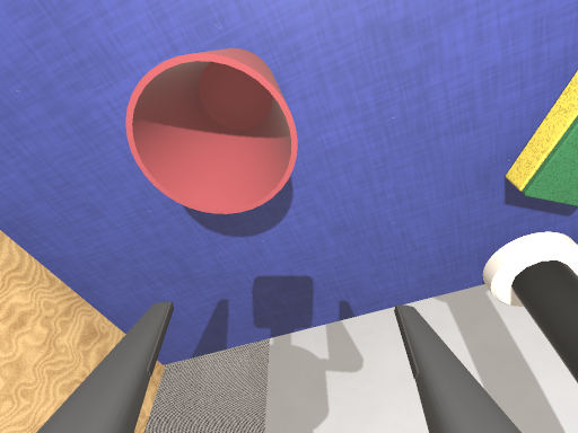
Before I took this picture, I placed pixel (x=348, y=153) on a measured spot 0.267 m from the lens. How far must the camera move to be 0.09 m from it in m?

That would be 0.177 m.

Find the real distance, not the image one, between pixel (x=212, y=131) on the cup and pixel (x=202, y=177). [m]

It comes to 0.052 m.

